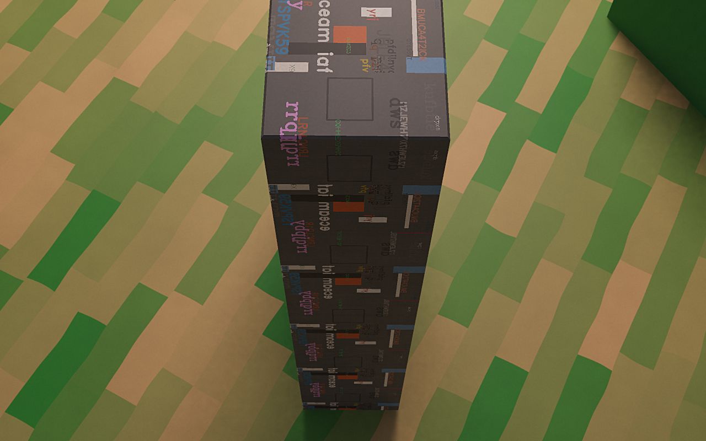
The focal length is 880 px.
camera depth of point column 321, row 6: 27.9 cm
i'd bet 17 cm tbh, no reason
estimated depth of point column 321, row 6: 27.9 cm
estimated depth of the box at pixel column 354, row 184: 27.9 cm
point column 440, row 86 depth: 26.4 cm
